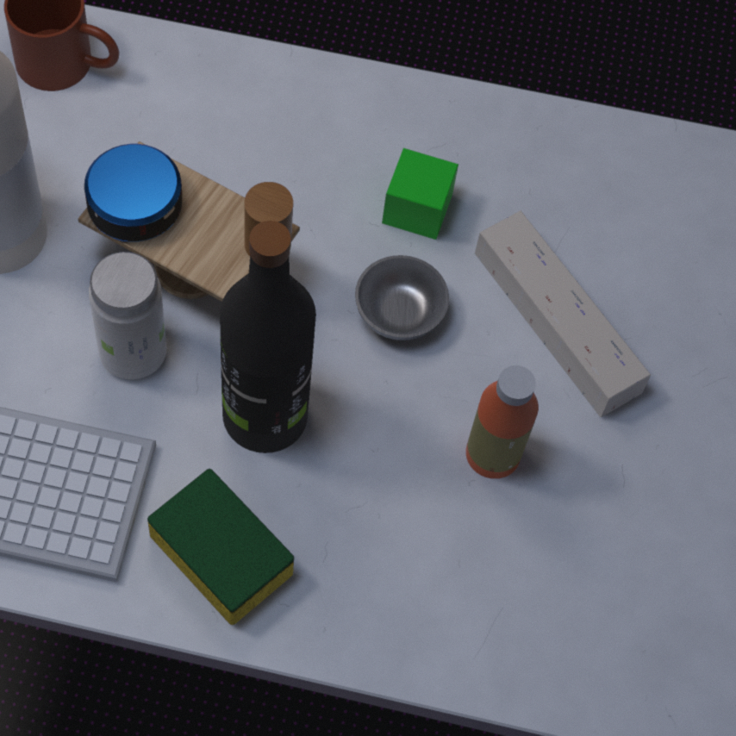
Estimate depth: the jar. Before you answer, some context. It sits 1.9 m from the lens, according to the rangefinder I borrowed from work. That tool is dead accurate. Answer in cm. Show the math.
Depth ≈ 190.0 cm (given)
So the depth is 190.0 cm.
